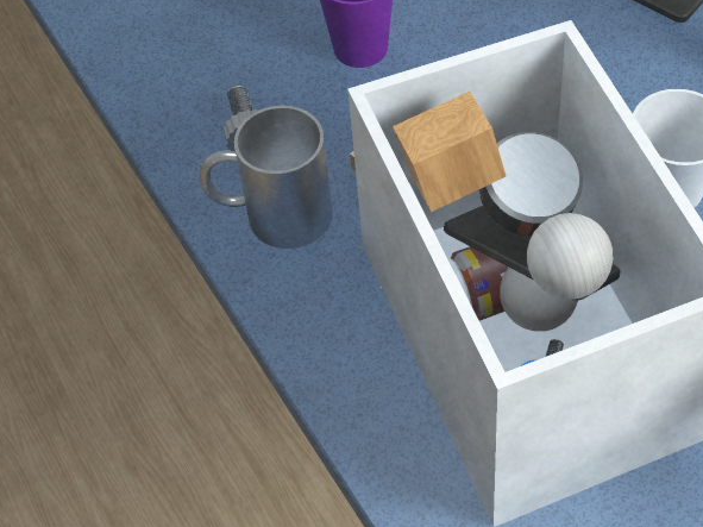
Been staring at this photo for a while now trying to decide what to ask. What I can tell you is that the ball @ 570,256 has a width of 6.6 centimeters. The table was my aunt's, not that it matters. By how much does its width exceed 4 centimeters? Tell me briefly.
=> It works out to 2.6 centimeters.
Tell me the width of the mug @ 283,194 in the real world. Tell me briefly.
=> In reality, the mug @ 283,194 is 12.2 centimeters wide.
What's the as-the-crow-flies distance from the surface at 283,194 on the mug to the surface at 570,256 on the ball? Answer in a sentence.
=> The direct distance between the surface at 283,194 on the mug and the surface at 570,256 on the ball works out to 30.8 centimeters.
